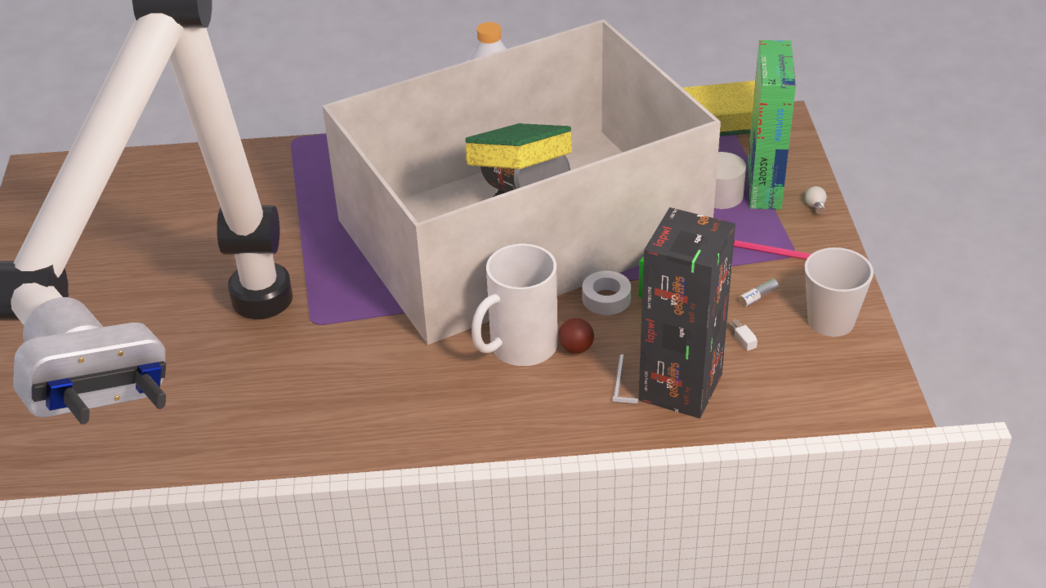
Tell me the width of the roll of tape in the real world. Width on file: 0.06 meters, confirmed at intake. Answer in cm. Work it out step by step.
Physical size ≈ 6.0 cm (given)
Answer: 6.0 cm
